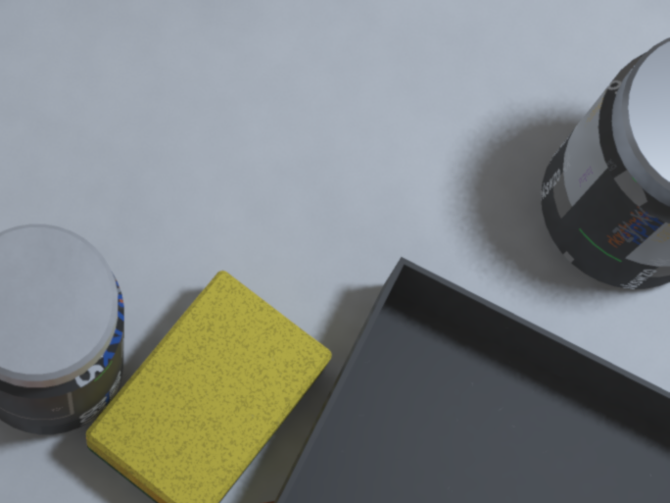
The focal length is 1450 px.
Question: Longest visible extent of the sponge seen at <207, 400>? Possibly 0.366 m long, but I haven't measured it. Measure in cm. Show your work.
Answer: Depth ≈ 59.3 cm
Opposite edges: (137, 487), (276, 310)
Span in pixels = √((276 − 137)² + (487 − 310)²) = 225 px
Physical span = depth × span in pixels ÷ focal length = 59.3 × 225 ÷ 1450 = 9.2 cm
